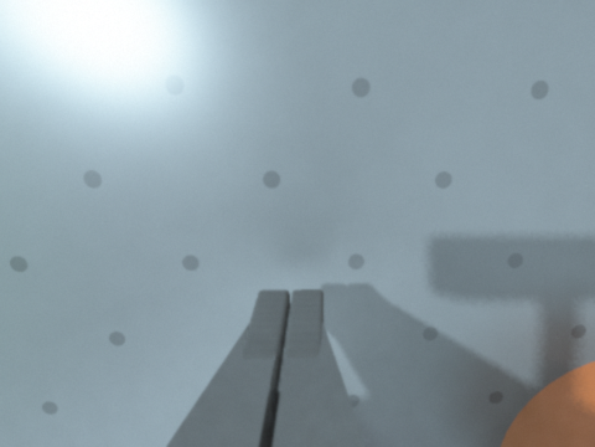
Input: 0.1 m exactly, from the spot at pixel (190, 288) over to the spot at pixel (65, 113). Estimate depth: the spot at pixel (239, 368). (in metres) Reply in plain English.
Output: That's 0.1 m.
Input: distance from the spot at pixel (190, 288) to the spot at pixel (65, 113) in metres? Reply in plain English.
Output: Straight line: 0.1 m.
